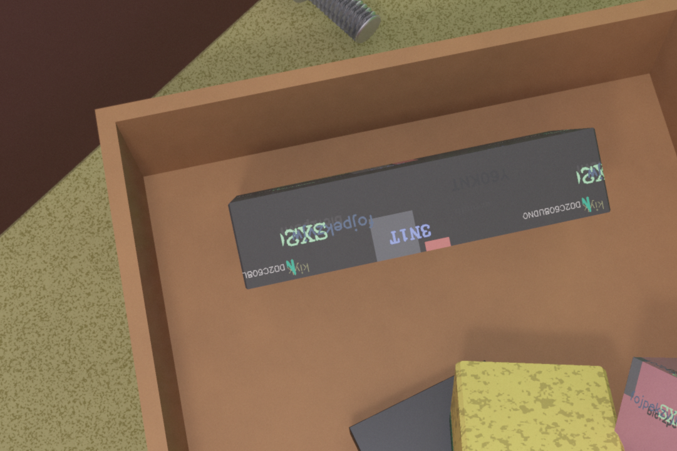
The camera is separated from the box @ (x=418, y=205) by 56 centimeters.
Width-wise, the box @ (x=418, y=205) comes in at 4 centimeters.
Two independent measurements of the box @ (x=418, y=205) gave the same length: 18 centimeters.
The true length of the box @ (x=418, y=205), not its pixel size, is 18 centimeters.
